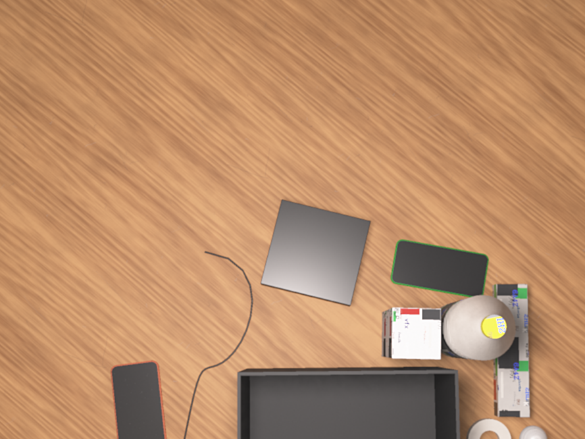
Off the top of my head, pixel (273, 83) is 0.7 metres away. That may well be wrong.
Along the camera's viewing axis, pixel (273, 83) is 1.6 metres out.
